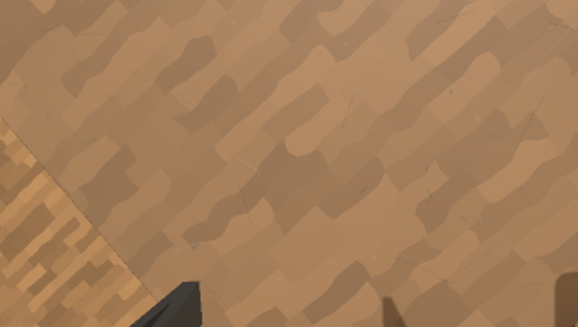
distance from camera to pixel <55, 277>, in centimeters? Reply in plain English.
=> Close to 114 cm.
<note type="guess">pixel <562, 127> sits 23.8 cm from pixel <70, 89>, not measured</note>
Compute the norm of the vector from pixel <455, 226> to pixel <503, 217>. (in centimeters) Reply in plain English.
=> I'd say 2.1 cm.
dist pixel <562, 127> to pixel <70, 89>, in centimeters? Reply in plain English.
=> Close to 22.5 cm.
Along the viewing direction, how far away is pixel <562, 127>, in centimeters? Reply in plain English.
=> About 23.6 cm.
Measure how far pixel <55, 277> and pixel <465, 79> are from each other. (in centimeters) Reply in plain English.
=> Close to 101.4 cm.
